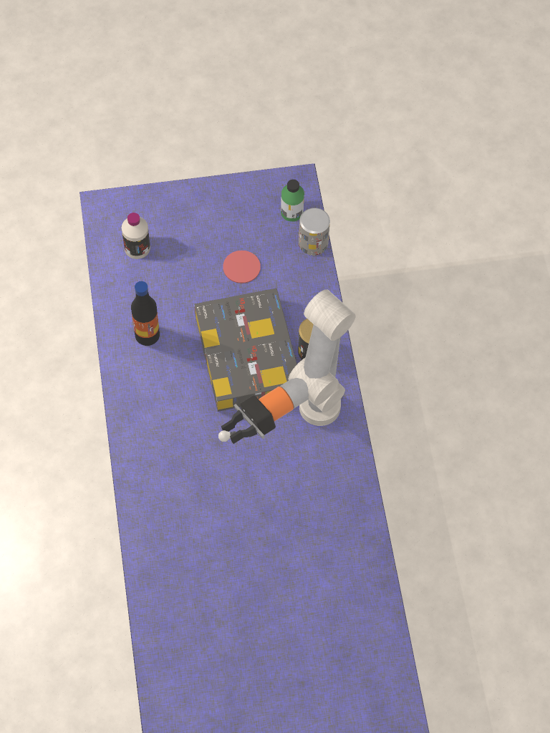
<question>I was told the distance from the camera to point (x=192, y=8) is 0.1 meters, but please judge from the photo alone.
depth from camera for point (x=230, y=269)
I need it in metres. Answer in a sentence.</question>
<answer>That's 3.78 meters.</answer>
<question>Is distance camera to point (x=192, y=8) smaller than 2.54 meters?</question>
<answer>no</answer>
